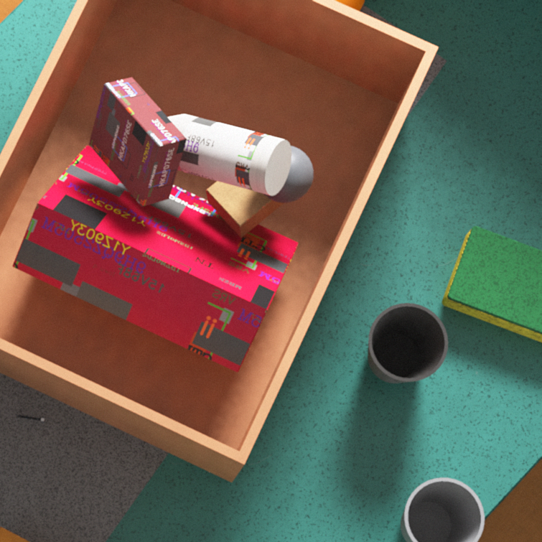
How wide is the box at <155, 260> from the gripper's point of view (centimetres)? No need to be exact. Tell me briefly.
I'd say 21 cm.
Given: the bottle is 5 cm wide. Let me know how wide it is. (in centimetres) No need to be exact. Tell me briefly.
5 cm wide.
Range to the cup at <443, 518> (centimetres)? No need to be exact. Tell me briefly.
That's 196 cm.
